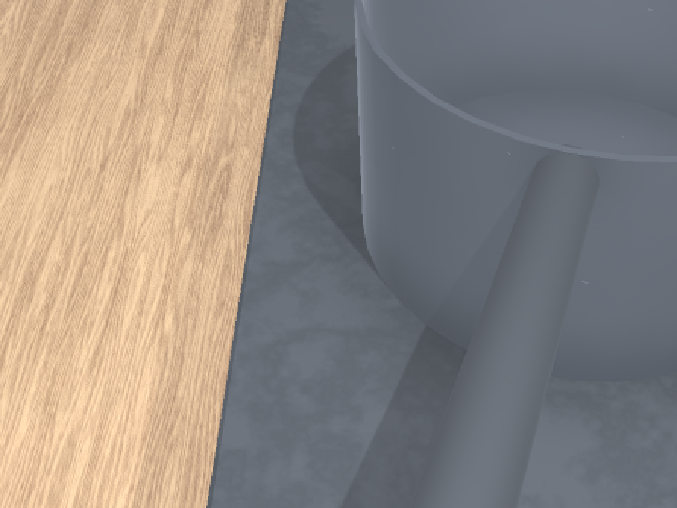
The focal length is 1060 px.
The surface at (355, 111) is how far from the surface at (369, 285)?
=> 12.4 centimeters
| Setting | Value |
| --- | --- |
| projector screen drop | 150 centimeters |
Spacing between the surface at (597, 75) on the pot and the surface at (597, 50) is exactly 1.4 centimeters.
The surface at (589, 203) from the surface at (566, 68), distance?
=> 23 centimeters
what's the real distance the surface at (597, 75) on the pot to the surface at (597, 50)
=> 1.4 centimeters
